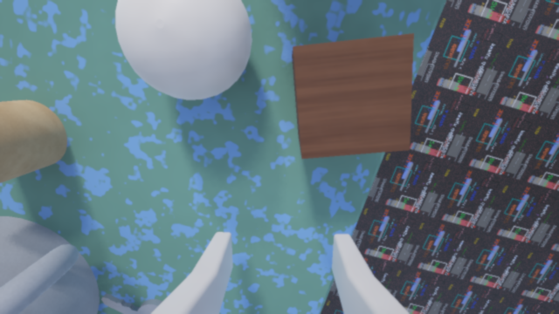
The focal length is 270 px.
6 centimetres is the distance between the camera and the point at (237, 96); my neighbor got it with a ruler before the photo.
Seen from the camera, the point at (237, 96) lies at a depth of 6 centimetres.
